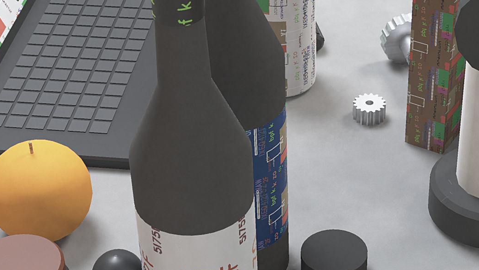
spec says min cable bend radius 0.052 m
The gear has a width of 0.029 m.
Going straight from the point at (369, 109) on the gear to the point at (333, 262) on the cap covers 0.208 m.
